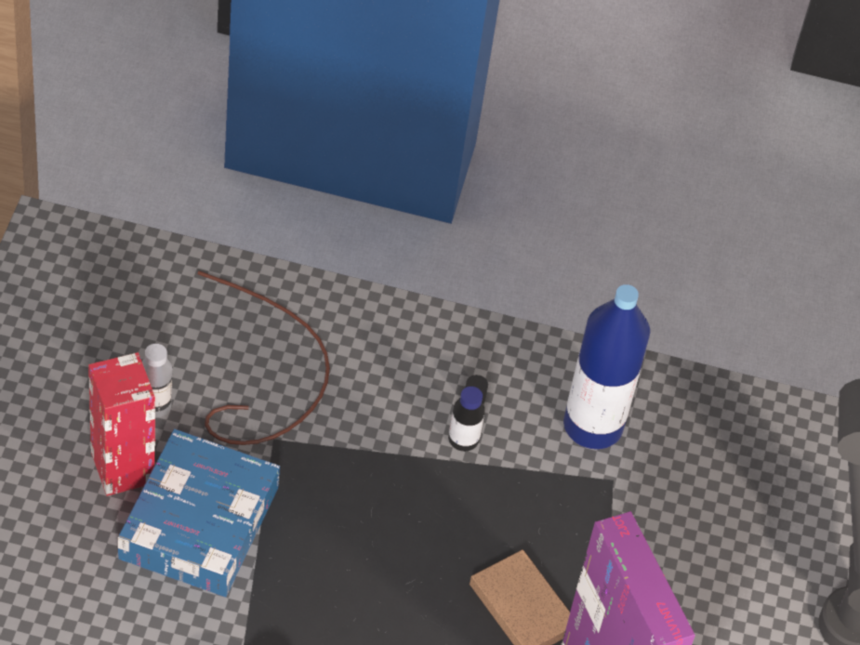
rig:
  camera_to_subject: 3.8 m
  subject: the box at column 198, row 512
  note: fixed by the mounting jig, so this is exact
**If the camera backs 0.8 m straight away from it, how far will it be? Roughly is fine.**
4.6 m.

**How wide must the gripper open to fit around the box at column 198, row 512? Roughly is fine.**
0.2 m.

